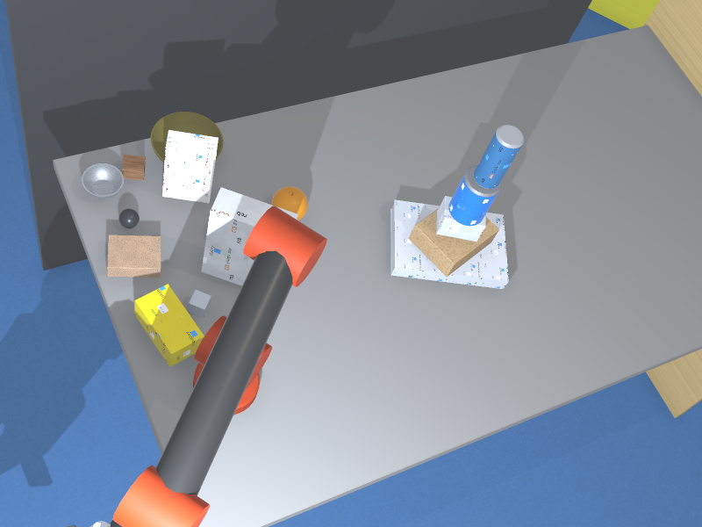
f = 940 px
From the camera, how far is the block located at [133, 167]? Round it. 1.9 m, roughly.
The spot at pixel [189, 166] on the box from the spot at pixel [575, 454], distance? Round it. 1.5 m
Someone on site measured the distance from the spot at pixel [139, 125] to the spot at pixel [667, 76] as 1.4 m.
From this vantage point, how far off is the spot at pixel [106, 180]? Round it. It's 2 m away.
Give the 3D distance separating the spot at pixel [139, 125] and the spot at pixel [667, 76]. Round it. Straight line: 1.4 m.
